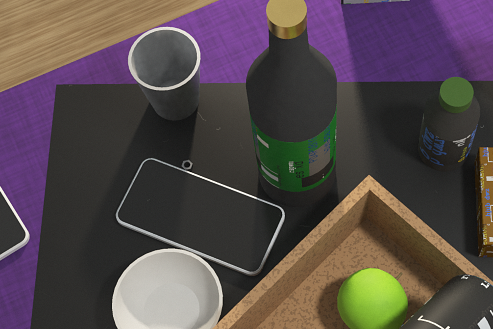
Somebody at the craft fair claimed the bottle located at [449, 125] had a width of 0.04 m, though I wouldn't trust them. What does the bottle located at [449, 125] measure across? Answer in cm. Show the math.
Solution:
Depth ≈ 100.3 cm
Edge pixels: (422, 118), (476, 129)
Apparent span = √((476 - 422)² + (129 - 118)²) = 55 px
Focal length ≈ 1090 px
Actual span = depth · apparent span / focal length = 100.3 · 55 / 1090 = 5.1 cm
